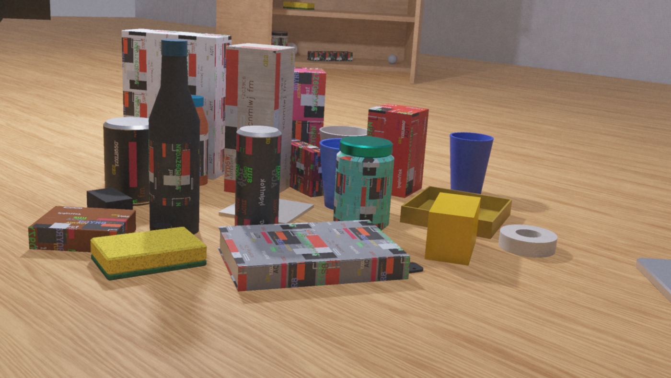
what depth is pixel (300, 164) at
43.1 inches
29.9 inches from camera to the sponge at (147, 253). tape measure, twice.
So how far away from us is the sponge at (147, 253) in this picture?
29.9 inches
